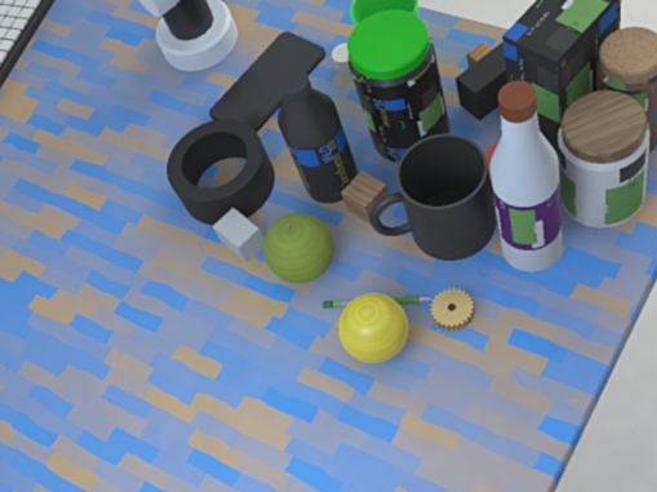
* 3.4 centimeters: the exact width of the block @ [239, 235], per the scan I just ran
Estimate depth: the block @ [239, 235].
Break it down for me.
Real size = 3.4 cm (your figure)
Opposite edges: (228, 246), (251, 223)
Apparent size = √((251 - 228)² + (246 - 223)²) = 33 px
Focal length ≈ 970 px
Depth = focal length × real size / apparent size = 970 × 3.4 / 33 = 99.9 cm
